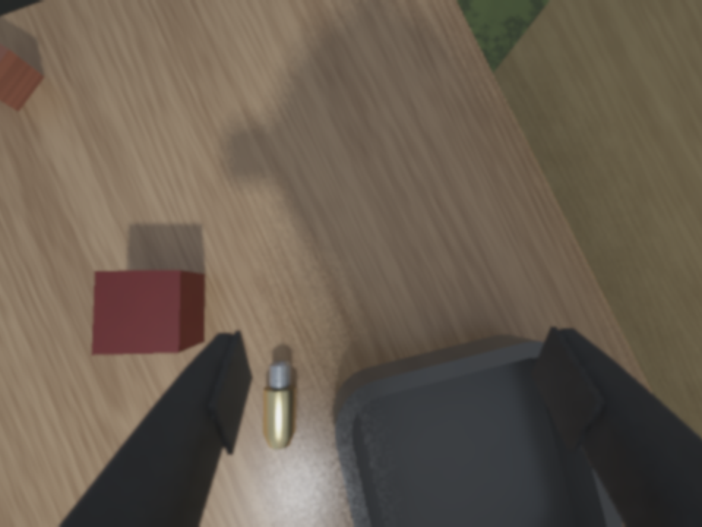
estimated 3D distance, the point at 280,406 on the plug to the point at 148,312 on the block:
8 centimeters
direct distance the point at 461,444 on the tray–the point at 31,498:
23 centimeters
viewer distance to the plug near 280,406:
19 centimeters
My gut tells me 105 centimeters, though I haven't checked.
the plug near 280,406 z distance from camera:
19 centimeters
